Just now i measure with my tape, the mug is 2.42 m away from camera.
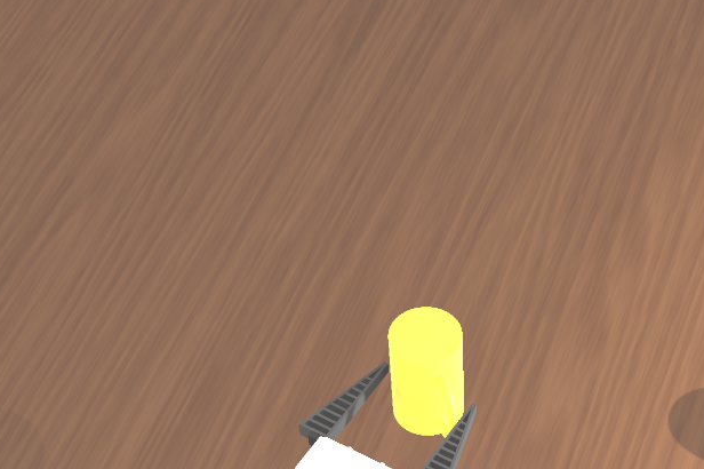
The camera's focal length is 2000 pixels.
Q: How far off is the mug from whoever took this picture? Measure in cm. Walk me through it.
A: Distance from the camera = 242.0 cm, as given
Answer: 242.0 cm
